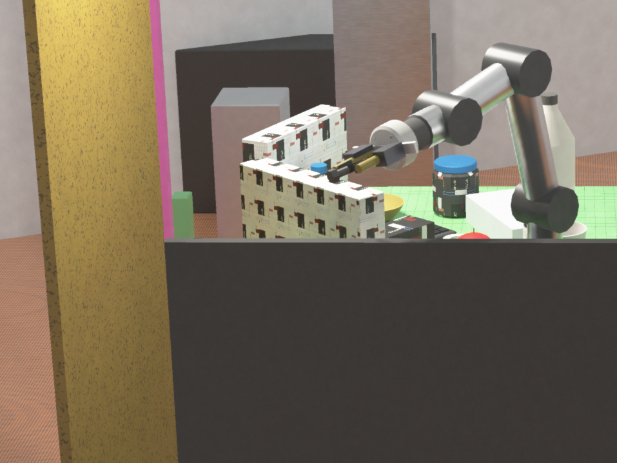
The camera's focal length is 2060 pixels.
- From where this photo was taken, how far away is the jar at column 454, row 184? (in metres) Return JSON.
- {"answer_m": 3.8}
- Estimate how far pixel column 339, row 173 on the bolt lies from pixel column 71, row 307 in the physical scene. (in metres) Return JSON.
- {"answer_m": 0.6}
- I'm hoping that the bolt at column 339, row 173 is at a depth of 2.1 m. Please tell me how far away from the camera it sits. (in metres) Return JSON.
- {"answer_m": 3}
